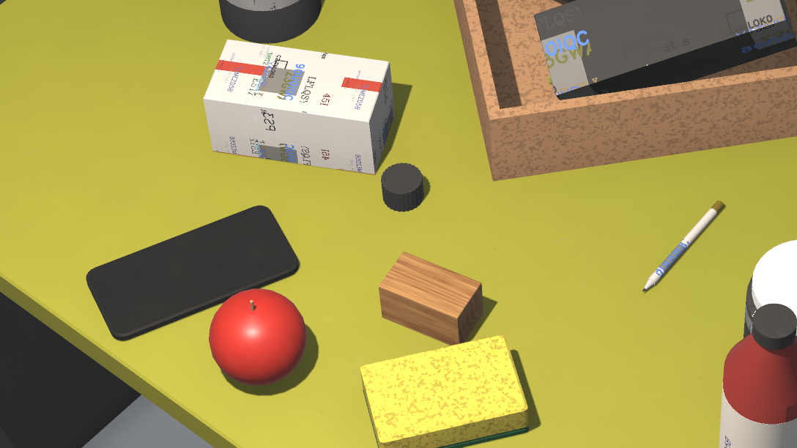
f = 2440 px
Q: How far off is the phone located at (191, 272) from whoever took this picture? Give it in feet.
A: 6.3 ft
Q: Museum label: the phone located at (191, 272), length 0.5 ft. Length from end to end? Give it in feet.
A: 0.5 ft
